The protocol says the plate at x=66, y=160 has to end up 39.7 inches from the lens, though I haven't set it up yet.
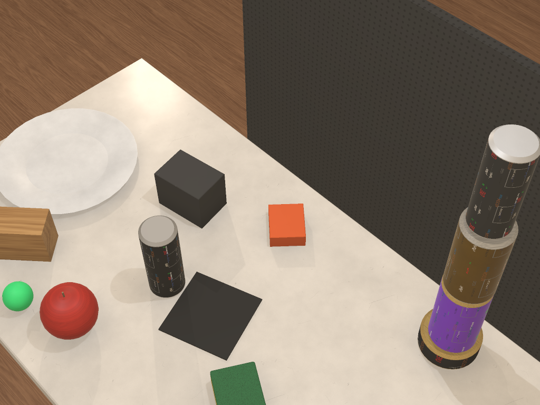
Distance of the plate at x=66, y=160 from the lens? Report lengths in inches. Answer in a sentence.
It's 53.1 inches away.
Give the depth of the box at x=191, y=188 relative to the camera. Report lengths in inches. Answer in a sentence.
It's about 48 inches away.
